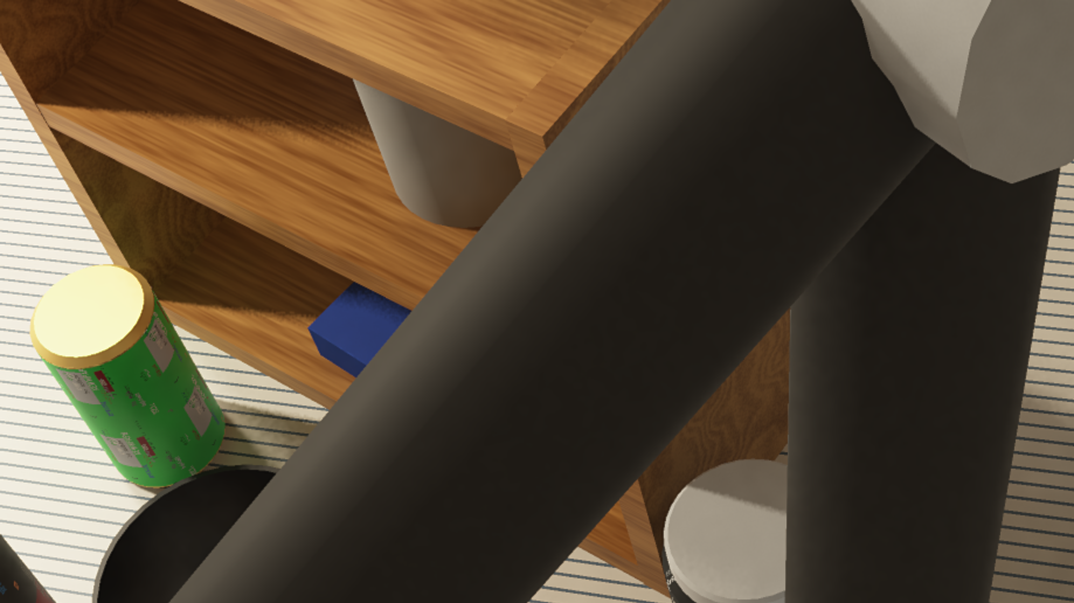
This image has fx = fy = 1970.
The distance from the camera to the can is 100cm.
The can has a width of 6cm.
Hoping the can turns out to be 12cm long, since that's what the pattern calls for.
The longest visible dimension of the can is 13cm.
